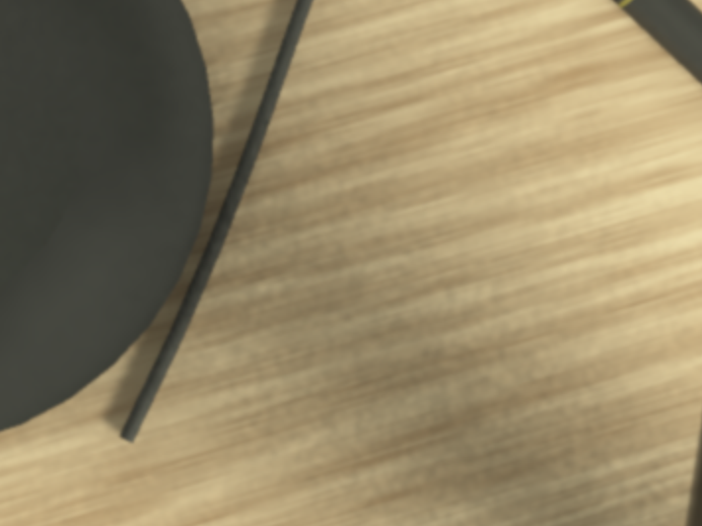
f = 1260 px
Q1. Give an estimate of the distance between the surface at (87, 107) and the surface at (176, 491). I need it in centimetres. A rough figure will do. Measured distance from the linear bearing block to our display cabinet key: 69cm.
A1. 12cm.

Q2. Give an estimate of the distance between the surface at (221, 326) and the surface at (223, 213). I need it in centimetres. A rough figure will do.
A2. 4cm.

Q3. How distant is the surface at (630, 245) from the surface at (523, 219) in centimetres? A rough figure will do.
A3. 4cm.

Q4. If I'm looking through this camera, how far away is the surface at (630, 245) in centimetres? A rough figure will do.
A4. 41cm.

